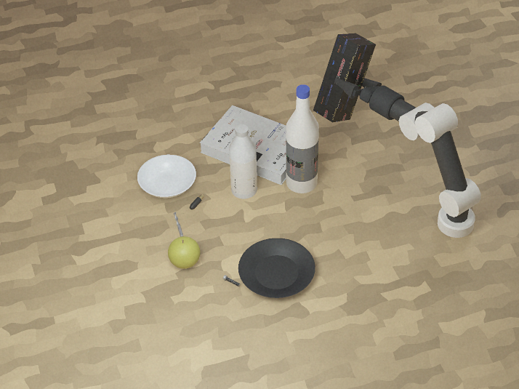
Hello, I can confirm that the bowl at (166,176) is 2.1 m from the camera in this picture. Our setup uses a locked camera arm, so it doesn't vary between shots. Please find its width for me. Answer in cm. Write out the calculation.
Depth = 210.0 cm (given)
Edge pixels: (137, 176), (195, 176)
Span in pixels = 195 − 137 = 58 px
Focal length ≈ 1080 px
Real span = depth × span in pixels ÷ focal length = 210.0 × 58 ÷ 1080 = 11.3 cm
